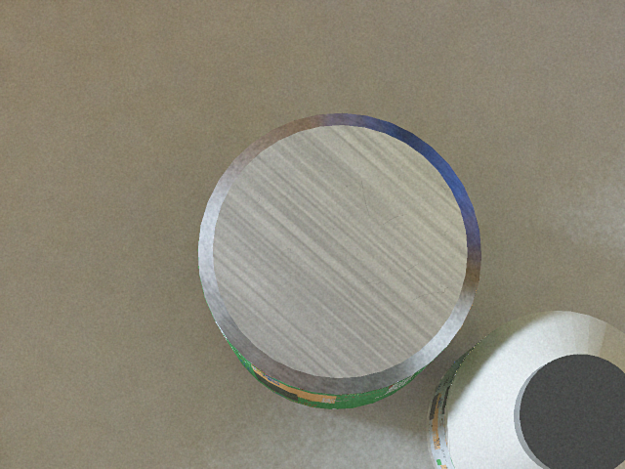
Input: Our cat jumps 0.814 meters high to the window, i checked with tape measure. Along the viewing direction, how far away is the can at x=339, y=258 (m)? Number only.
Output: 0.468
